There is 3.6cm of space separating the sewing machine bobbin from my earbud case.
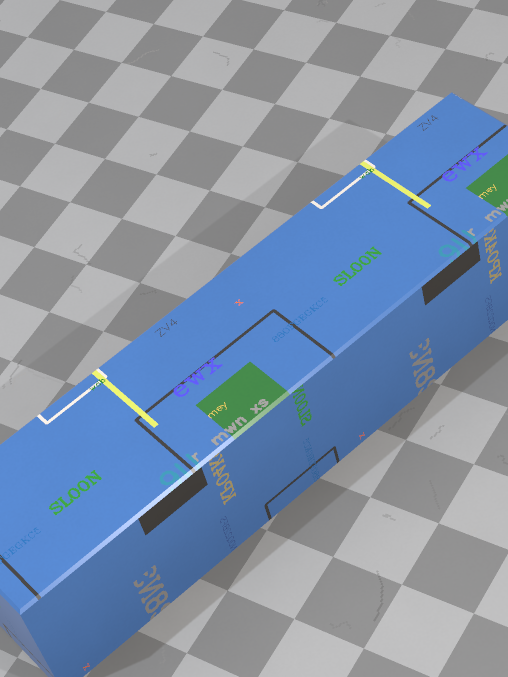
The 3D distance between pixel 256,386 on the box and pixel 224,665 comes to 7cm.
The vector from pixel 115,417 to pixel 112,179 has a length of 13cm.
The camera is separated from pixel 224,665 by 45cm.
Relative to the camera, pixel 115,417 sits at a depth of 46cm.
